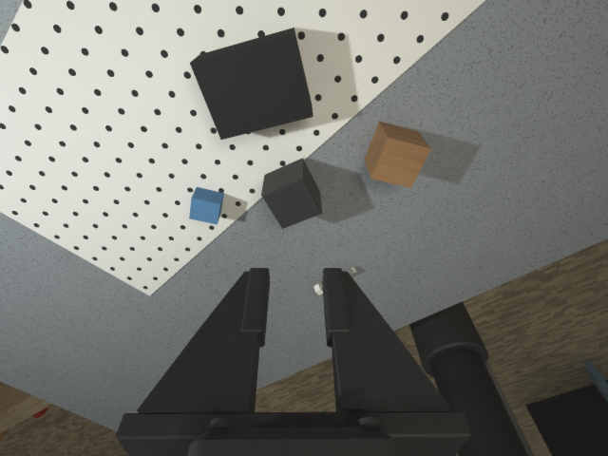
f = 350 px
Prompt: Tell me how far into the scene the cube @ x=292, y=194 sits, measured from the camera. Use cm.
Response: 30 cm

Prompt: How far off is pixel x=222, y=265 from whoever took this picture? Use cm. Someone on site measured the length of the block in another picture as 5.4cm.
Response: 40.3 cm

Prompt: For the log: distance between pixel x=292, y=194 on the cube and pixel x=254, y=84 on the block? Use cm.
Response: 9.2 cm

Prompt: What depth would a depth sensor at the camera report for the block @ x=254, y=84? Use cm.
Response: 25.5 cm

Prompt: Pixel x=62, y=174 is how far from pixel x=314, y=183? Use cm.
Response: 23.9 cm

